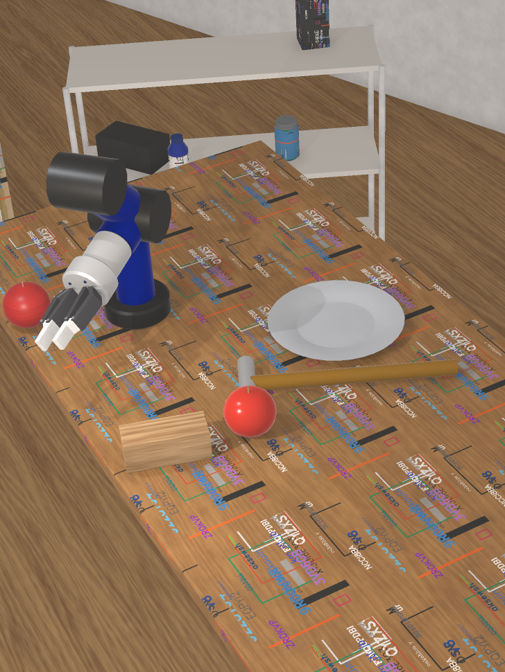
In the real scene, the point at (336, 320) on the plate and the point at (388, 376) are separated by 0.18 m, point to point.
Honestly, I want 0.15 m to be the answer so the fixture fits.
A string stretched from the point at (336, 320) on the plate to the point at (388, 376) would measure 0.18 m.
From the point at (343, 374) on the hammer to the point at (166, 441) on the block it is 0.31 m.
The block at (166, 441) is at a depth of 1.94 m.
